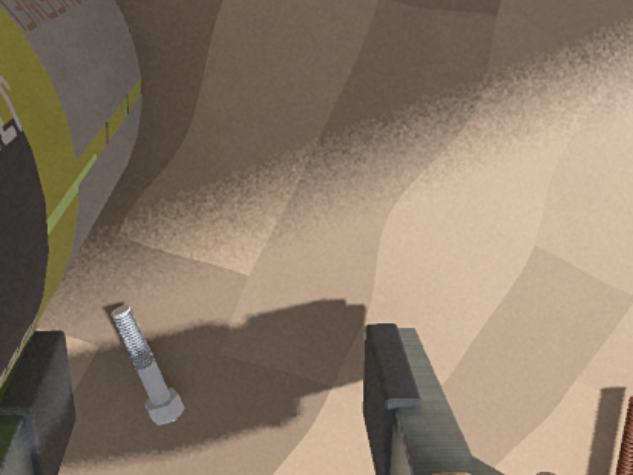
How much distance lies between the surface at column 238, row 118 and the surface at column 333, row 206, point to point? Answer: 29 mm
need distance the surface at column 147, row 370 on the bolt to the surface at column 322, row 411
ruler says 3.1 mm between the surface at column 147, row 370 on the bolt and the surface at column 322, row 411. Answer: Roughly 45 mm. The 3.1 mm figure must have the wrong number or unit.
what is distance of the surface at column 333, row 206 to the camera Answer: 184 mm
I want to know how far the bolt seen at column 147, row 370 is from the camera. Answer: 191 mm
